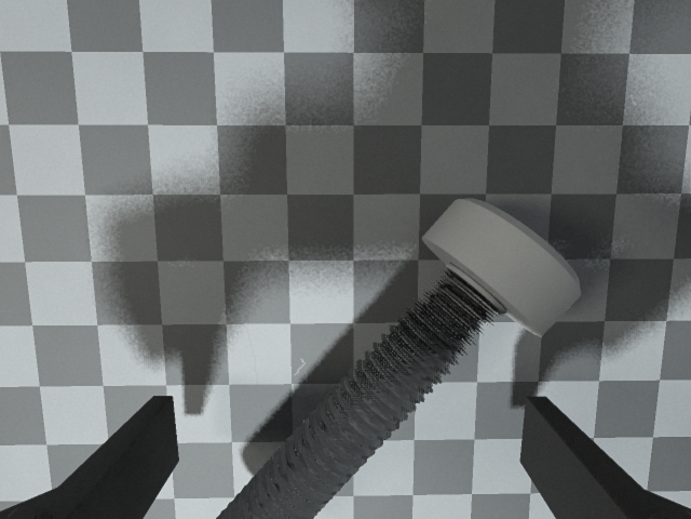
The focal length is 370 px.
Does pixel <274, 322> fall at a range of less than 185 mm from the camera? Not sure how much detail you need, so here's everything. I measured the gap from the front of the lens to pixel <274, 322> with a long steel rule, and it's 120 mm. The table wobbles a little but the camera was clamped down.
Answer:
Yes
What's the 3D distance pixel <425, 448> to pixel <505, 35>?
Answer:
132 mm
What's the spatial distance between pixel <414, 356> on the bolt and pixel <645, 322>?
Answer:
85 mm
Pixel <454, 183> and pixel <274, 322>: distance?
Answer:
71 mm
